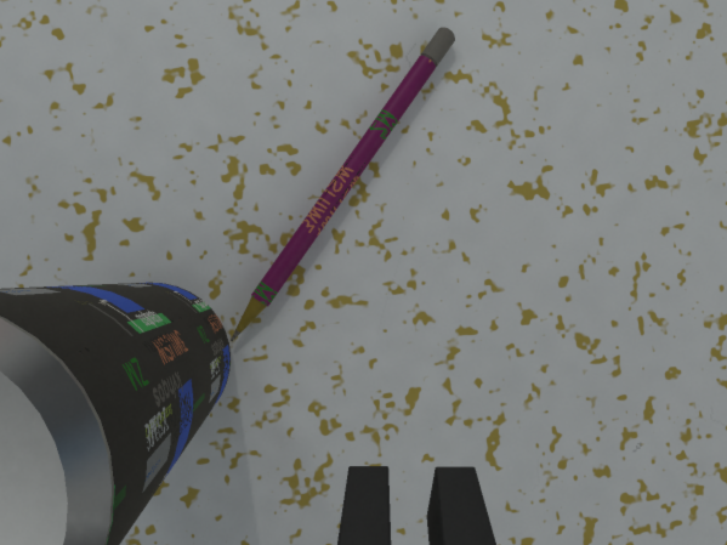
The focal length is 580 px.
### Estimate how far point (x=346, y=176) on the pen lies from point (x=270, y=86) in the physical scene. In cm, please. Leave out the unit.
4.3

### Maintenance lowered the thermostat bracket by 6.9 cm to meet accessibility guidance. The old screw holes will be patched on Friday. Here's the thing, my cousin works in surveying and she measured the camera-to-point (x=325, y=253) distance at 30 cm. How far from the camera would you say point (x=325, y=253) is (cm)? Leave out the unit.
30

